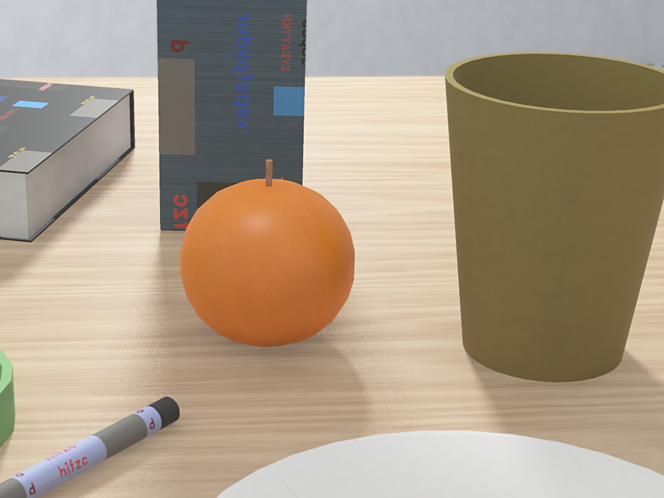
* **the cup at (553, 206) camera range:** 49.1 cm
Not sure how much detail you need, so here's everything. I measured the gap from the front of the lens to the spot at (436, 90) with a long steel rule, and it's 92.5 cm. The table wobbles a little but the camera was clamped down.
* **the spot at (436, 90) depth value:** 92.5 cm
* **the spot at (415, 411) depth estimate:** 50 cm
